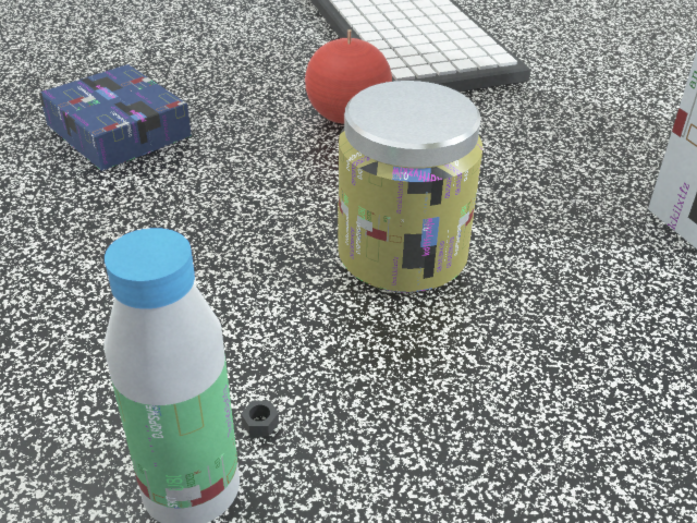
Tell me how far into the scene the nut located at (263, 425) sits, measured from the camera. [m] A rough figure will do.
0.39 meters.
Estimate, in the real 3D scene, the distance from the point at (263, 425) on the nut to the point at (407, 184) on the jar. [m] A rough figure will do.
0.14 meters.
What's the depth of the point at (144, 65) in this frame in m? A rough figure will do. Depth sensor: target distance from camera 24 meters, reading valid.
About 0.71 meters, going by the photo. Is 24 meters a typo?
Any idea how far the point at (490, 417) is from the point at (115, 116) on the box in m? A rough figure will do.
0.35 meters.
